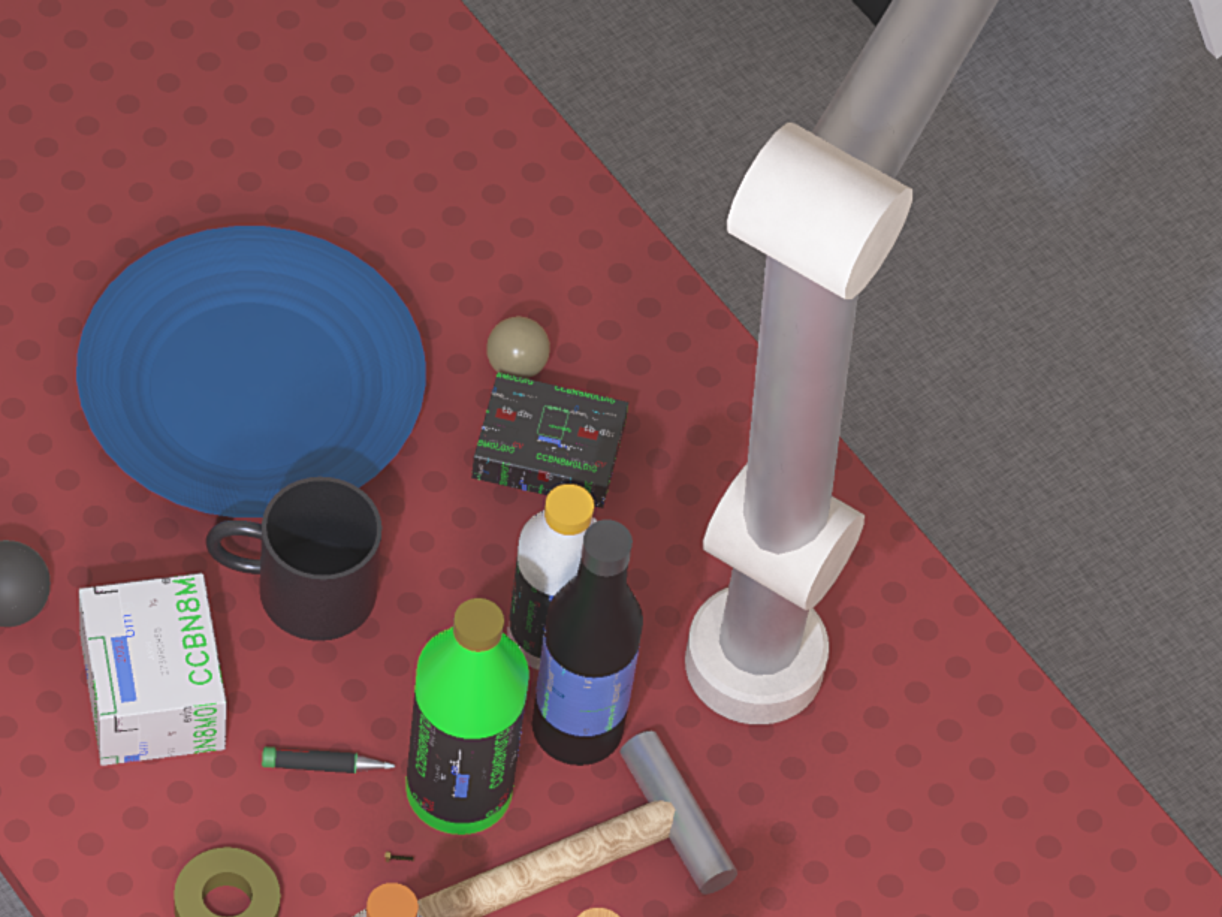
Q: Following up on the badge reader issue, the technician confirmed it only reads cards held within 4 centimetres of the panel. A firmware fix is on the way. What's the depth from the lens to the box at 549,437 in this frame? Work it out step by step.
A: True span ≈ 9.1 cm
Edge pixels: (484, 425), (616, 455)
Span in the image = sqrt((616 - 484)^2 + (455 - 425)^2) = 135 px
Focal length ≈ 4570 px
Distance = focal length * true span / span in the image = 4570 * 9.1 / 135 = 308.1 cm
